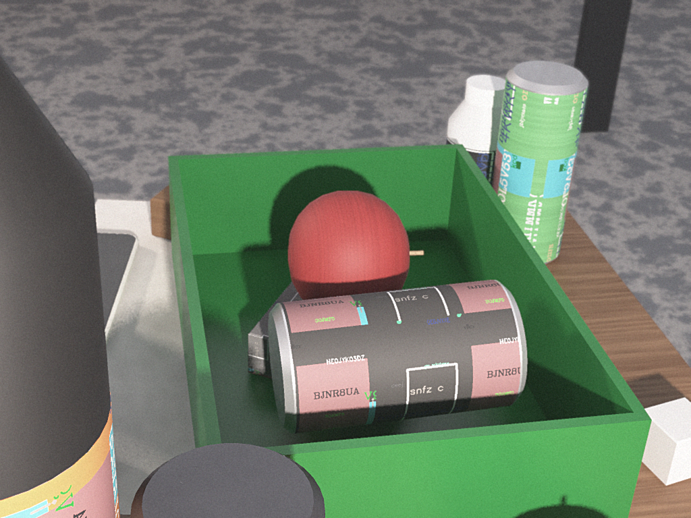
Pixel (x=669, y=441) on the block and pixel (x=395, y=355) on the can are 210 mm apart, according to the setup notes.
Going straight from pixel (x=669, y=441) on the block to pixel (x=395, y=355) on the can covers 210 mm.
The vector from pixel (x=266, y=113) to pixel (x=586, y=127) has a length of 1201 mm.
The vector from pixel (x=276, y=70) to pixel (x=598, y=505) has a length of 3897 mm.
